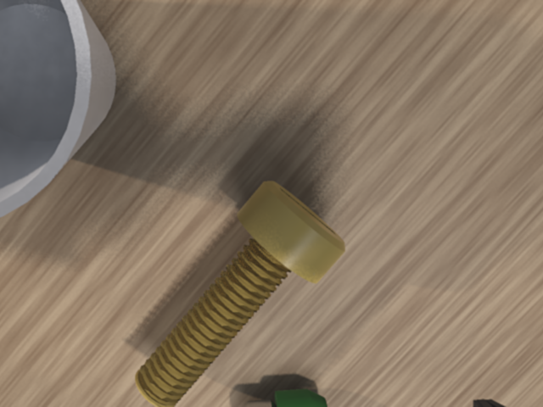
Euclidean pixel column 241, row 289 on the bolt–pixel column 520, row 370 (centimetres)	14
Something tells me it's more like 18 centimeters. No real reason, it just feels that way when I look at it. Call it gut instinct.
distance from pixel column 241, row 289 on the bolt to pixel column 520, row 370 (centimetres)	14
